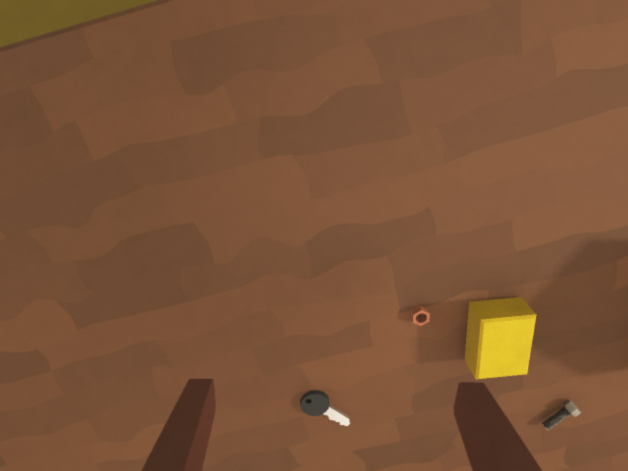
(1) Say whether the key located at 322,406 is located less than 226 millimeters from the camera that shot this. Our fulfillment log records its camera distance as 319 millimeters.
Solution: No.
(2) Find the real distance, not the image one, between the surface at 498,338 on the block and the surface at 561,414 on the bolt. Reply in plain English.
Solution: I get 112 millimeters.
